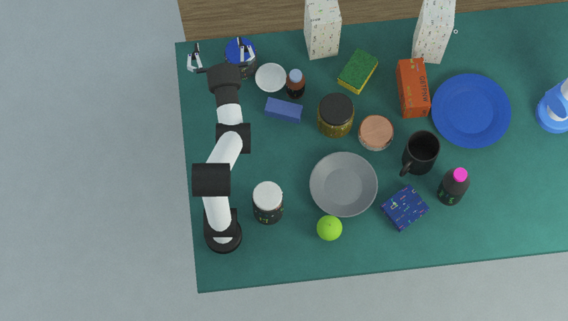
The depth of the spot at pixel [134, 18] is 3.6 meters.
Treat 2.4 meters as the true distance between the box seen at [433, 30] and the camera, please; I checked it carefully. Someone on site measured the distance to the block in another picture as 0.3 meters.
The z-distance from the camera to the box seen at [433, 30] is 2.4 meters.
